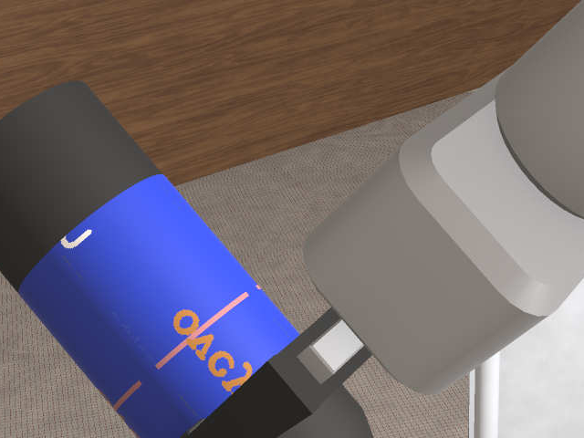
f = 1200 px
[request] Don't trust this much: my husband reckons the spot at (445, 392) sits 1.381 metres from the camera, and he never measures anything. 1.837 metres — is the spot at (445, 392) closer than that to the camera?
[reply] No
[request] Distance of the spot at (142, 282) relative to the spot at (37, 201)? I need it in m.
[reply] 0.04 metres
